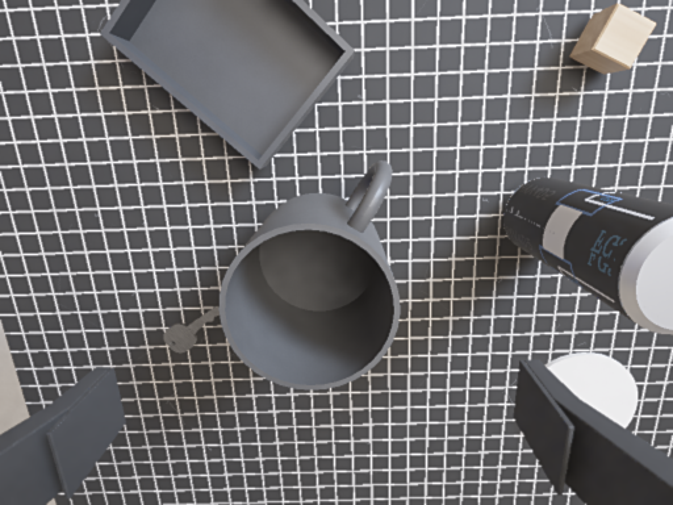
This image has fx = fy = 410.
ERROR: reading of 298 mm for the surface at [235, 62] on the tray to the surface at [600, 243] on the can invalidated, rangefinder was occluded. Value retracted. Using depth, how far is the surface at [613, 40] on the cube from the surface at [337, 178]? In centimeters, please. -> 18.1
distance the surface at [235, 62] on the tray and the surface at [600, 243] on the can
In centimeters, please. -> 23.1
